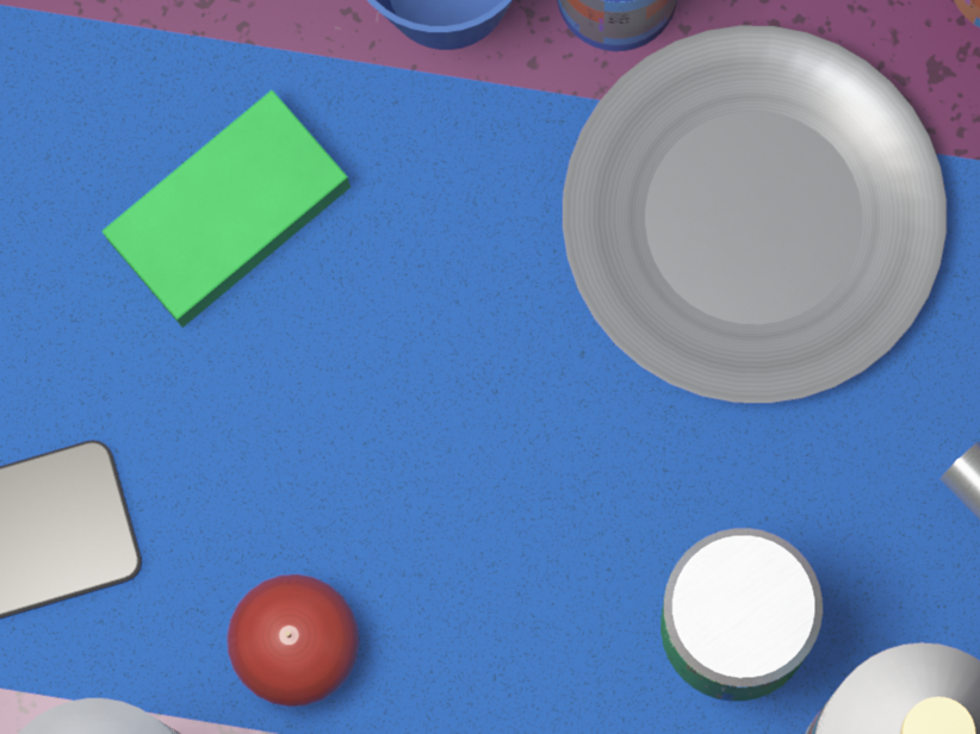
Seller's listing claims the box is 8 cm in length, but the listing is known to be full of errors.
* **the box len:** 11 cm
